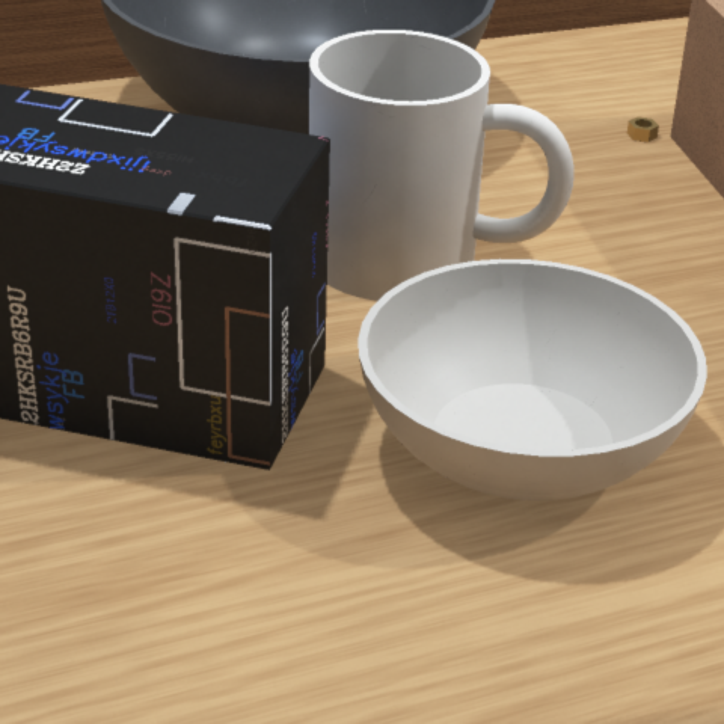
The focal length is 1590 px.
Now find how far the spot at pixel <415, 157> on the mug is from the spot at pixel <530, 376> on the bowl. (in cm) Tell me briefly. Around 9.2 cm, point to point.
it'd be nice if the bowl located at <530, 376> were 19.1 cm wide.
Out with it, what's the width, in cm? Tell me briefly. Probably around 11.2 cm.
